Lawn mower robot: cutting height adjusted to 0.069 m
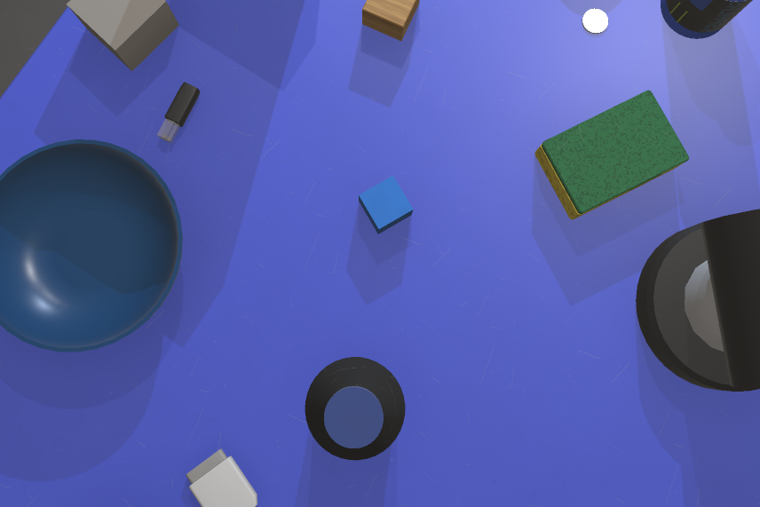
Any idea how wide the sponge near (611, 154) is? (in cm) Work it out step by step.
Depth ≈ 70.7 cm
Edges: (592, 117), (629, 190)
Size in pixels = √((629 - 592)² + (190 - 117)²) = 82 px
Focal length ≈ 960 px
Real size = depth × size in pixels / focal length = 70.7 × 82 / 960 = 6.0 cm
